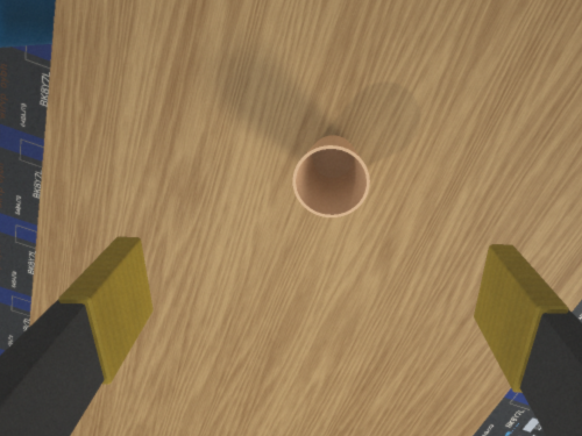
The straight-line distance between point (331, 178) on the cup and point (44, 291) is 43.4 cm.
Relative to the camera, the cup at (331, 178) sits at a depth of 46.1 cm.
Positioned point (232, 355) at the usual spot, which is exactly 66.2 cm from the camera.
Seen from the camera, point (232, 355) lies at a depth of 66.2 cm.
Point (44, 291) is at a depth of 64.6 cm.
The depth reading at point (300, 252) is 56.5 cm.
